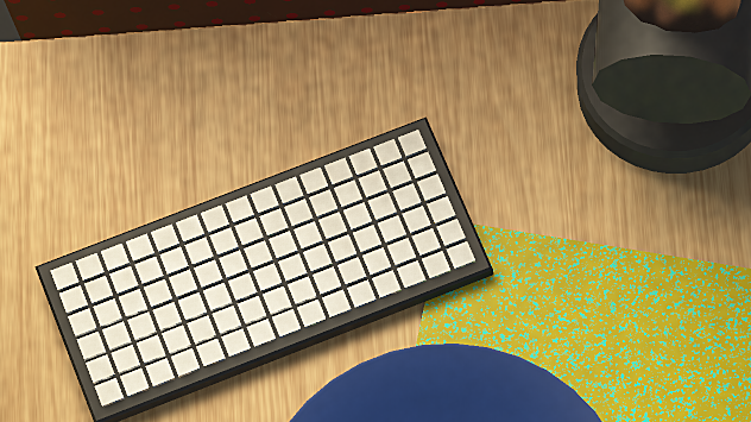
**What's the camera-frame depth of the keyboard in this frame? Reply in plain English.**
Estimated at 2.1 meters.

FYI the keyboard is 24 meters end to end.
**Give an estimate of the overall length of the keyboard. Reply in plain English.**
That 24 meters doesn't fit this picture. I'd estimate 0.3 meters.

